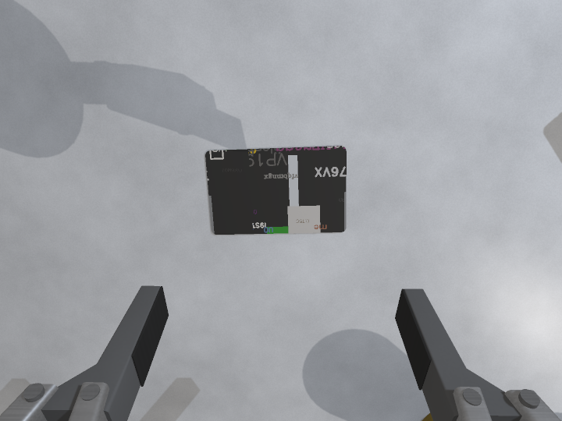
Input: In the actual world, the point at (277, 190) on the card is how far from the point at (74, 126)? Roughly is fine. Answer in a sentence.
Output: The segment joining the point at (277, 190) on the card and the point at (74, 126) has a length of 0.13 m.
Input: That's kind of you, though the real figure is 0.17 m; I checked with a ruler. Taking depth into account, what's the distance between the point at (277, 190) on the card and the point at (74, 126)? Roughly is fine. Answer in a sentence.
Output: Measured in 3D, the distance from the point at (277, 190) on the card to the point at (74, 126) is 0.17 m.
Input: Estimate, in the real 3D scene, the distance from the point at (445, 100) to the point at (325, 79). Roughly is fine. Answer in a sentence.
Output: A straight line from the point at (445, 100) to the point at (325, 79) would be 0.09 m long.
